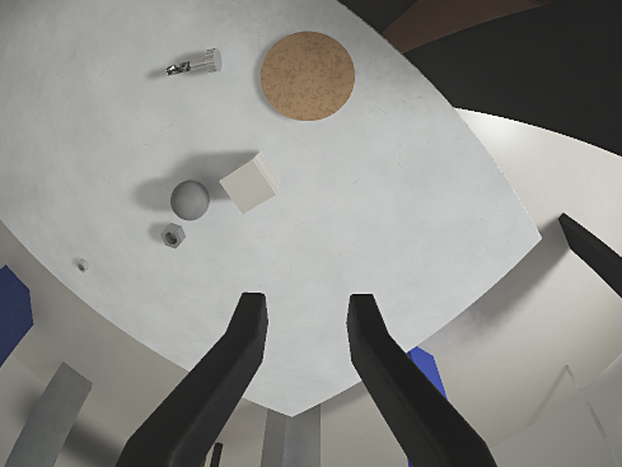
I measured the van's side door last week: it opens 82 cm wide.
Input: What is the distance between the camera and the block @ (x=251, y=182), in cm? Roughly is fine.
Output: 25
